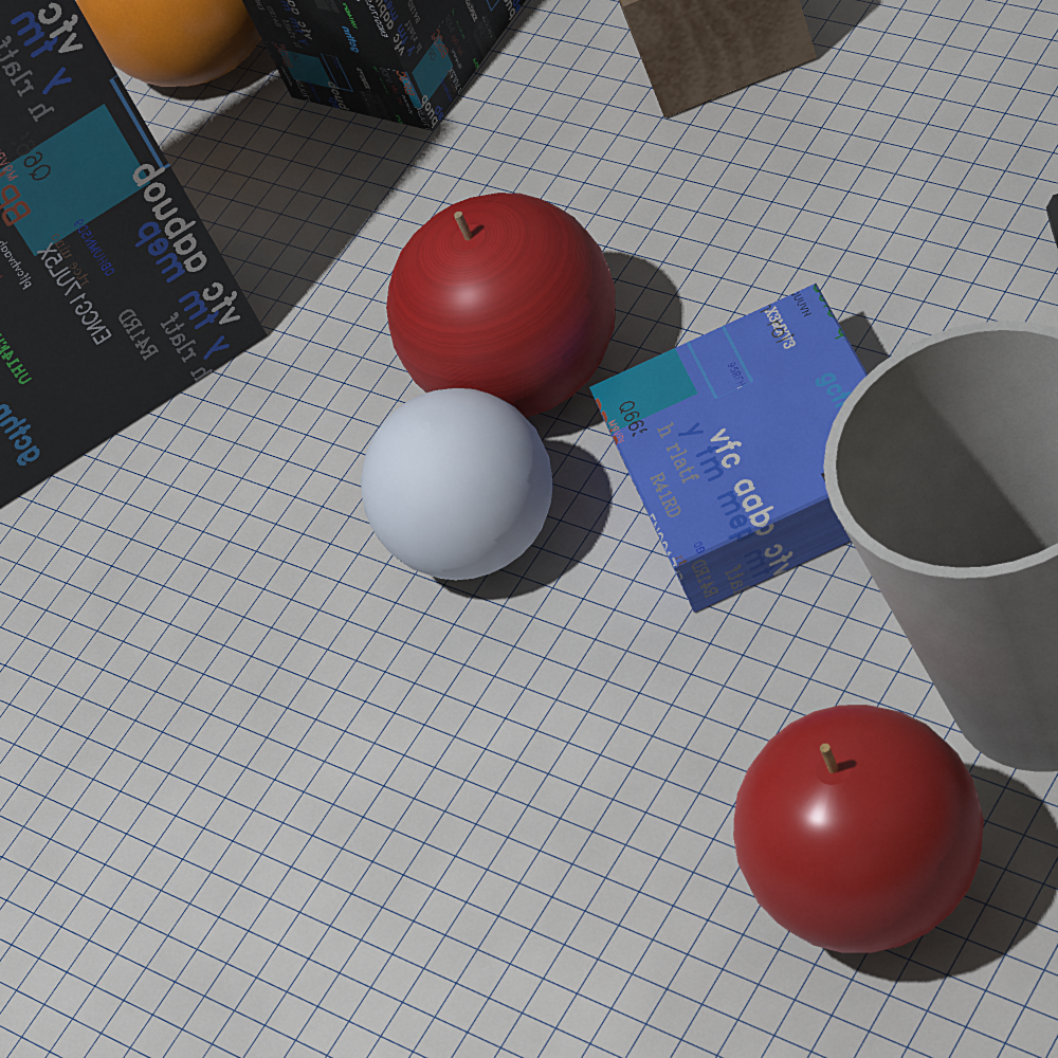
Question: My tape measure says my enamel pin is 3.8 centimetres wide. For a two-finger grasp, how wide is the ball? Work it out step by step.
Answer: Distance ≈ 82.8 cm
Endpoints: (389, 416), (524, 552)
Size in pixels = √((524 − 389)² + (552 − 416)²) = 192 px
Focal length ≈ 2830 px
Physical size = distance × size in pixels / focal length = 82.8 × 192 / 2830 = 5.6 cm
